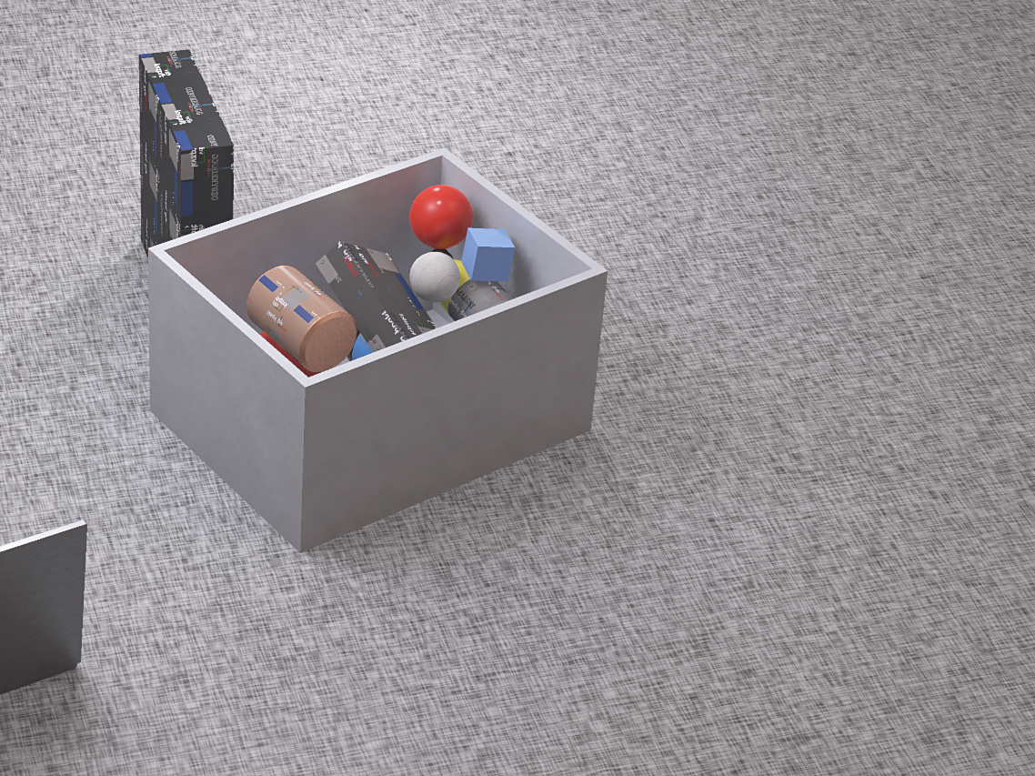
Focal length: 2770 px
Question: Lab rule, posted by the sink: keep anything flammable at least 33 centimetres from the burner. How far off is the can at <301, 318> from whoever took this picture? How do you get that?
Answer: Physical size ≈ 12.7 cm
Opposite edges: (257, 279), (345, 357)
Apparent size = sqrt((345 - 257)^2 + (357 - 279)^2) = 118 px
Depth = focal length * physical size / apparent size = 2770 * 12.7 / 118 = 298.1 cm
